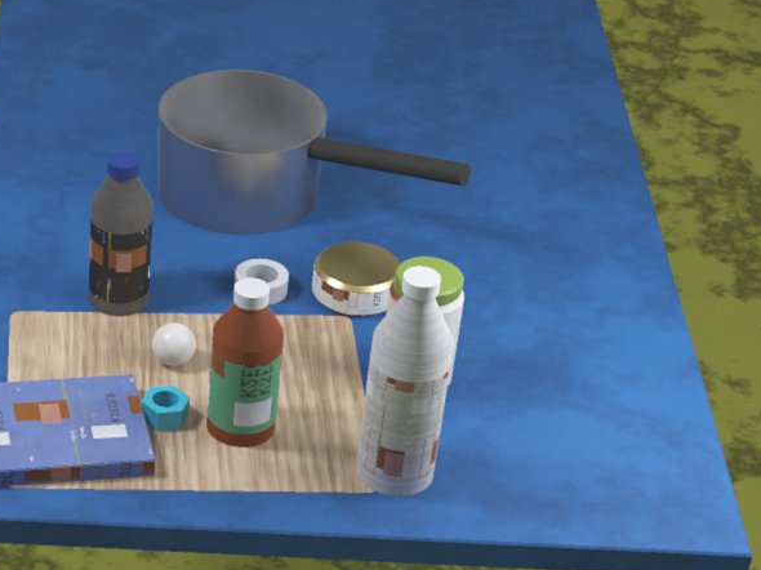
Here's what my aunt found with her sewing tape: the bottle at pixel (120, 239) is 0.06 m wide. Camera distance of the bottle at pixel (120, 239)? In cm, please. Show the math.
True size ≈ 6.0 cm, as given
Edge pixels: (91, 232), (152, 234)
Size in the image = √((152 − 91)² + (234 − 232)²) = 61 px
Focal length ≈ 2210 px
Distance from the camera = focal length × true size ÷ size in the image = 2210 × 6.0 ÷ 61 = 217.4 cm
